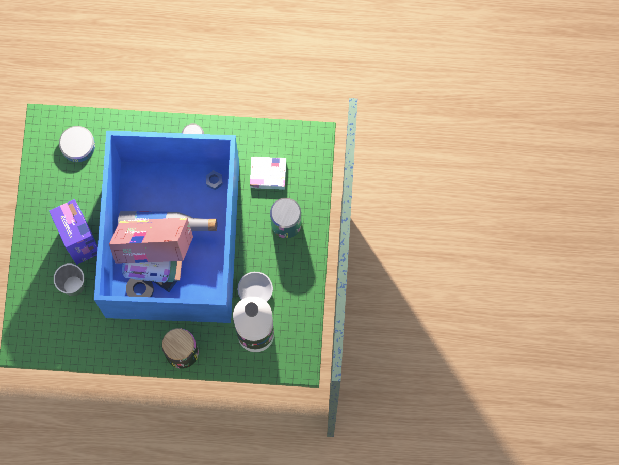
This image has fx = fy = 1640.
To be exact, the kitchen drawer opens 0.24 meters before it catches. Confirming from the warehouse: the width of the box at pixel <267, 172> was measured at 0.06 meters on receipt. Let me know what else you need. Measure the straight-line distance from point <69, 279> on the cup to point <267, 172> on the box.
0.39 meters

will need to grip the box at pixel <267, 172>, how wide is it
0.06 meters

